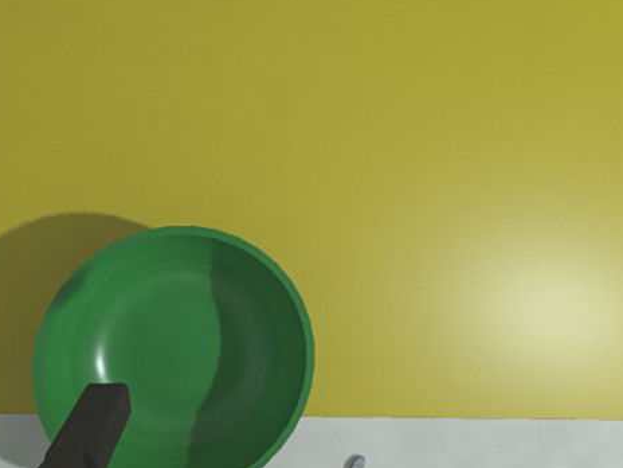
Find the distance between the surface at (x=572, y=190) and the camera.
26.4 cm
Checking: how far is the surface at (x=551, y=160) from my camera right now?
26.1 cm
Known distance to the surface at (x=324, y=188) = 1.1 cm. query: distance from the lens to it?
Roughly 22.8 cm. The 1.1 cm figure must have the wrong number or unit.
